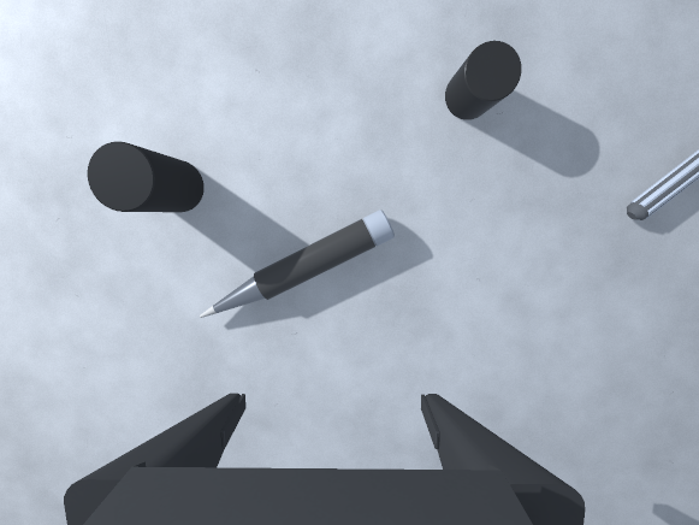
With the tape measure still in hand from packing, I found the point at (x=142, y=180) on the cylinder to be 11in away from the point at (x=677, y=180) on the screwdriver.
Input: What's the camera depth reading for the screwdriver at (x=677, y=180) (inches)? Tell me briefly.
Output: 8.2in.
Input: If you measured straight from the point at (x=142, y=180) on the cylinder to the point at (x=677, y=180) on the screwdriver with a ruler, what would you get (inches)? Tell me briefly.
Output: It comes to 11in.
